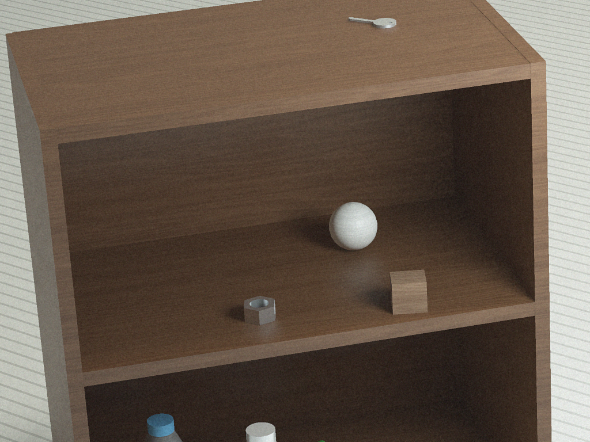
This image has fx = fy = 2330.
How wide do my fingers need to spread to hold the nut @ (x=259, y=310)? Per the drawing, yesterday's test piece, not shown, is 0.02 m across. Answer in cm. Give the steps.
Depth ≈ 245.4 cm
Endpoints: (244, 310), (275, 310)
Apparent size = 275 − 244 = 31 px
Real size = depth × apparent size ÷ focal length = 245.4 × 31 ÷ 2330 = 3.3 cm
